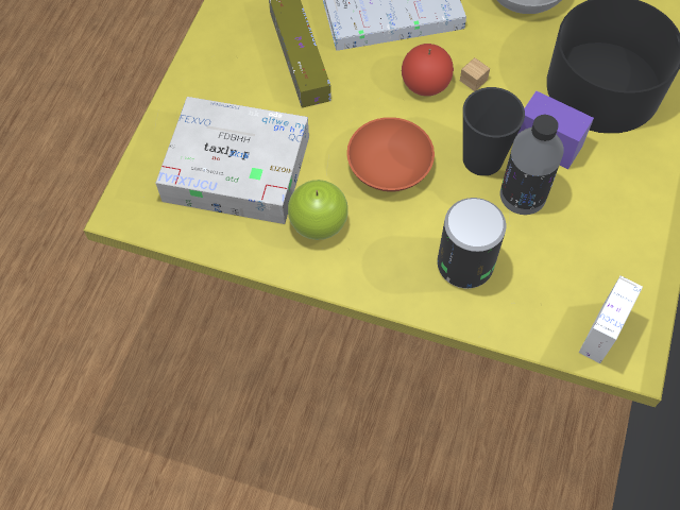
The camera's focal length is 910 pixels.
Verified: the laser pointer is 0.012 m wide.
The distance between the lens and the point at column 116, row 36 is 2.56 m.
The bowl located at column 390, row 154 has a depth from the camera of 1.263 m.
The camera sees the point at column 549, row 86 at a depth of 1.301 m.
